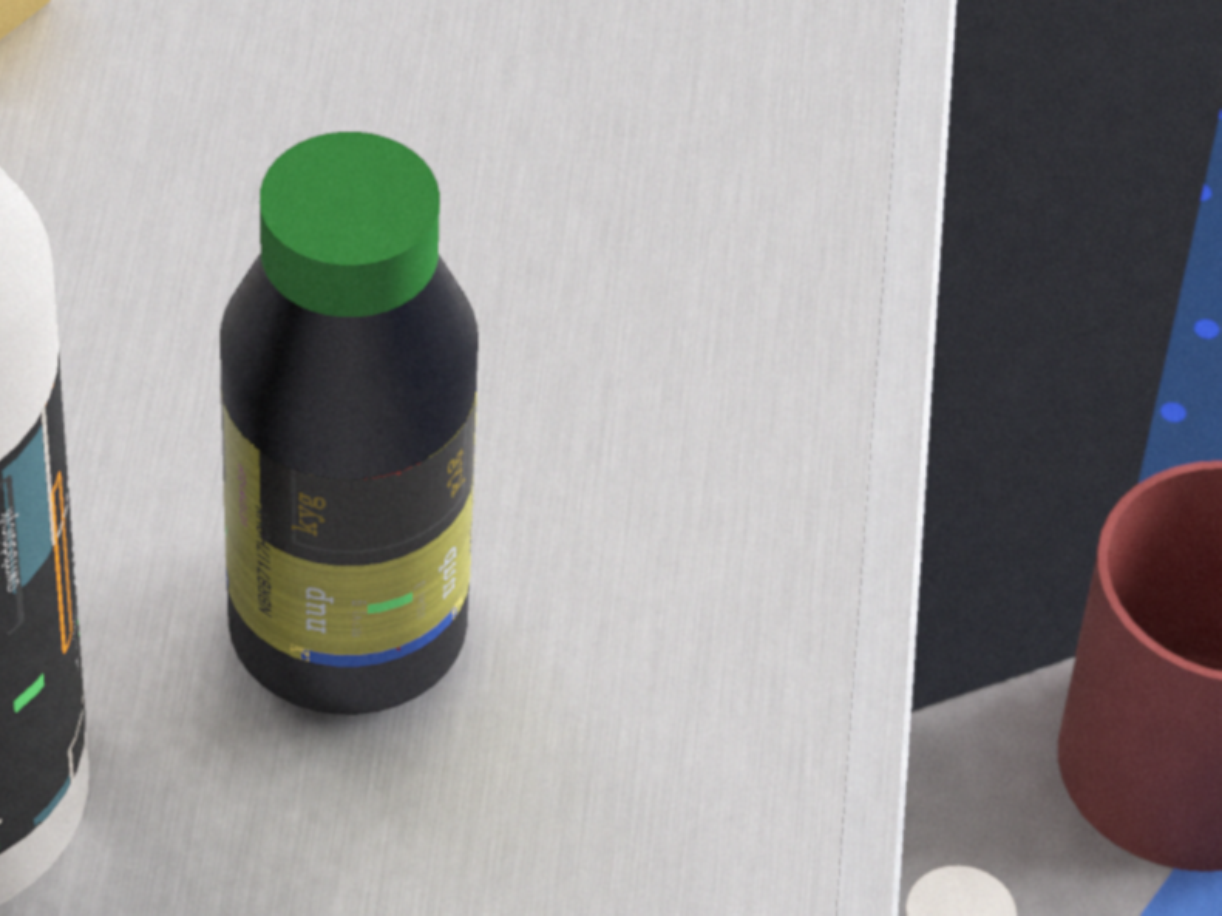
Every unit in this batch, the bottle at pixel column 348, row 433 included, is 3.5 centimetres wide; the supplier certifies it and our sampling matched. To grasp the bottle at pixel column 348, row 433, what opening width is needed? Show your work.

Physical span ≈ 3.5 cm, as given
No estimate is needed, so the answer is 3.5 cm.
